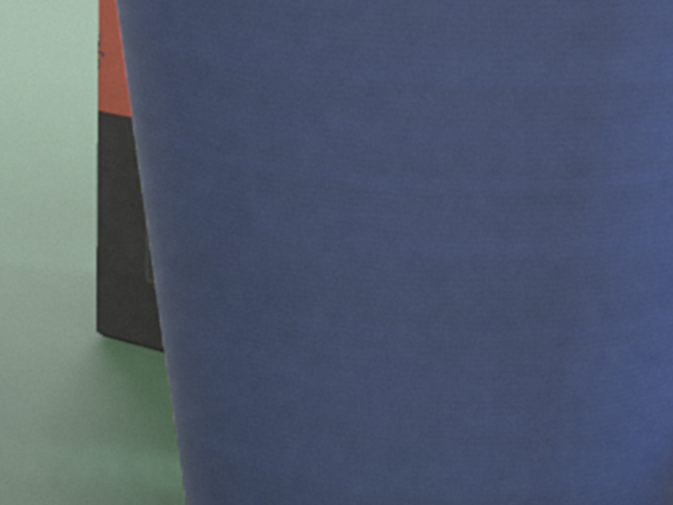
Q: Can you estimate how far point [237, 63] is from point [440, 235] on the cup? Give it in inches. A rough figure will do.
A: ~1 in
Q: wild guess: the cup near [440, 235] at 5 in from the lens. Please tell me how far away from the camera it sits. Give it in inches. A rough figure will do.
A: ~10 in
